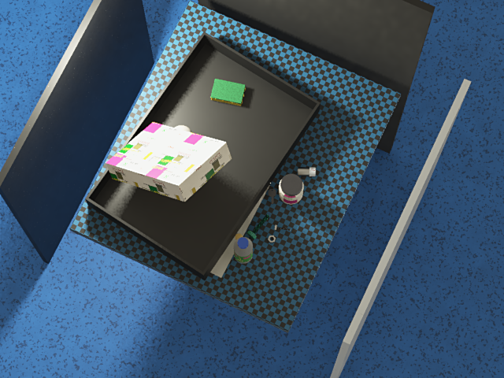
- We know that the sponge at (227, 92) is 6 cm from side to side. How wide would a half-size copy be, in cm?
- 3 cm.
